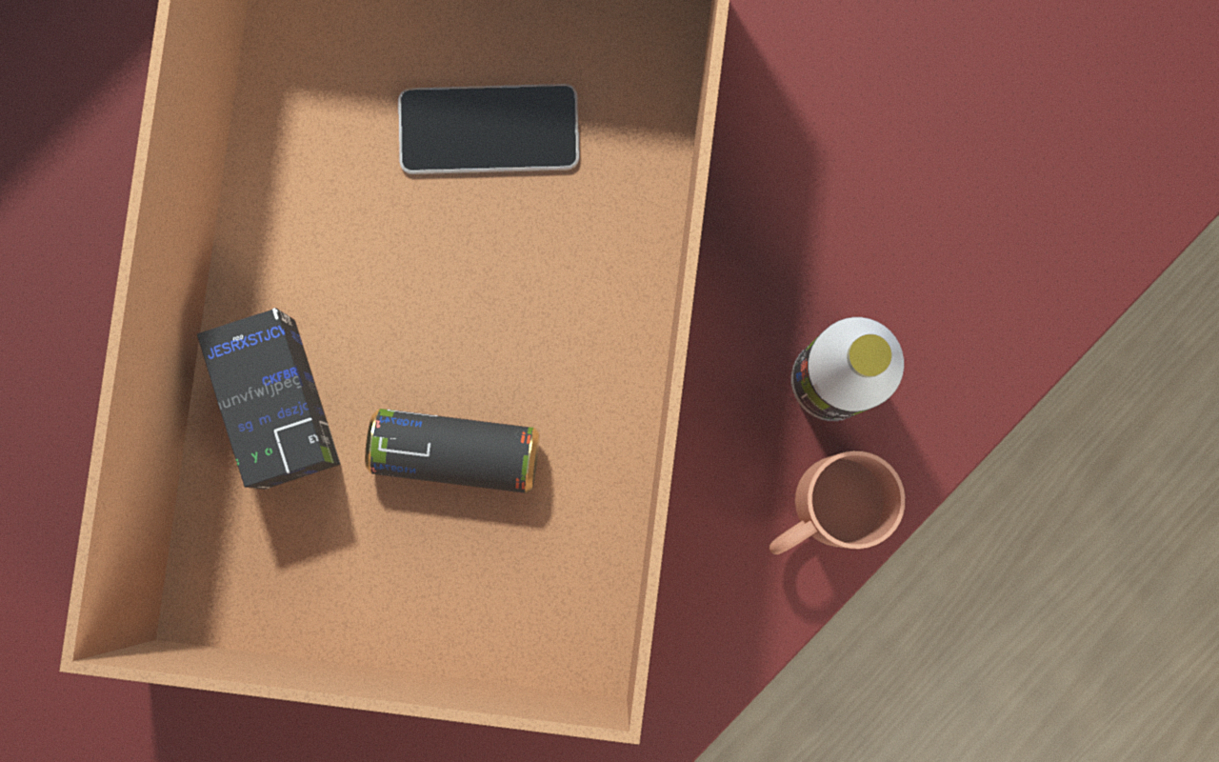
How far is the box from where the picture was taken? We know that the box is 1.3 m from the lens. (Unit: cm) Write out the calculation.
Distance from the camera ≈ 130.0 cm (given)
Answer: 130.0 cm
